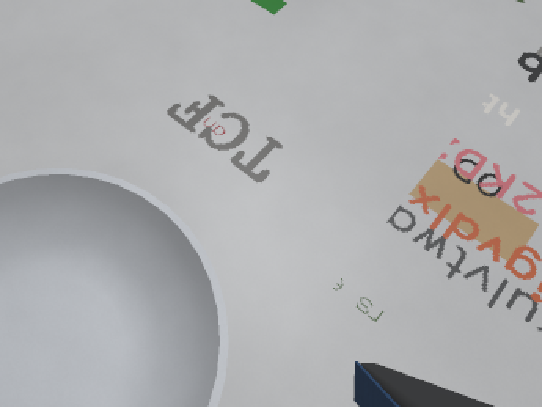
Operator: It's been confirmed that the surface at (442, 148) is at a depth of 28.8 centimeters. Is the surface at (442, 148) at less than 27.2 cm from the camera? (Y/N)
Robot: N
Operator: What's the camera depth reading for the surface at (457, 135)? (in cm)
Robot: 29.4
